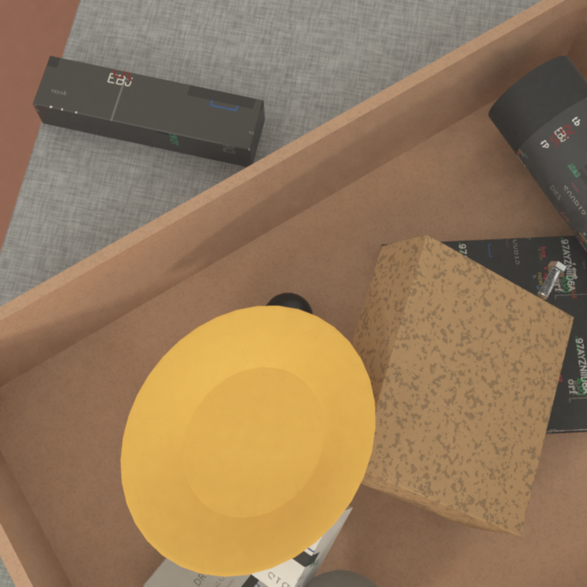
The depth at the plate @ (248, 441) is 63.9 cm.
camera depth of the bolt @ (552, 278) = 69.6 cm
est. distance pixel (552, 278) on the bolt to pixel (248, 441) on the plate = 25.2 cm
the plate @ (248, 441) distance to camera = 63.9 cm
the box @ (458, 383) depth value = 64.9 cm
